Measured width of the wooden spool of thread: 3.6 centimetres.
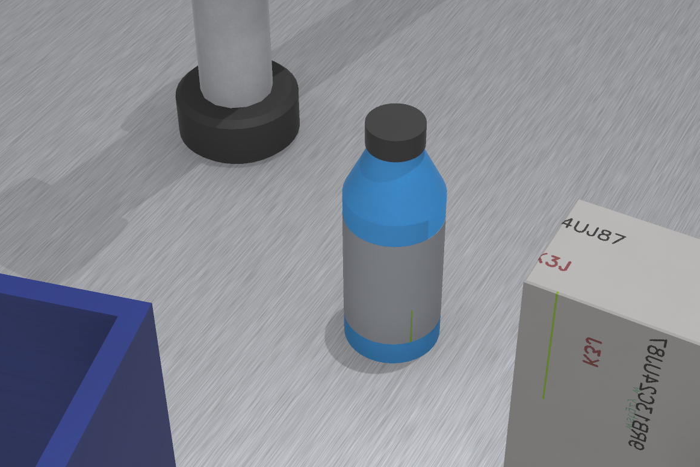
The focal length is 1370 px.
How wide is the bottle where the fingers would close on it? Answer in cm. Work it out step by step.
Depth ≈ 69.6 cm
Endpoints: (342, 233), (444, 233)
Apparent size = 444 - 342 = 102 px
Physical size = depth * apparent size / focal length = 69.6 * 102 / 1370 = 5.2 cm
